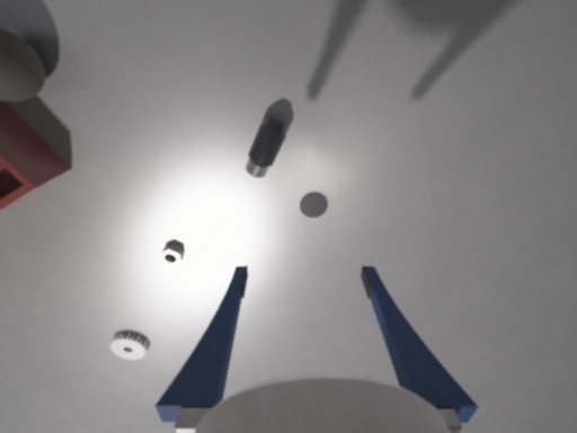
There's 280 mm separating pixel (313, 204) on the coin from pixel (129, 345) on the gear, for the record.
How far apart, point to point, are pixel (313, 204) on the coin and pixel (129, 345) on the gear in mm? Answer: 280 mm.
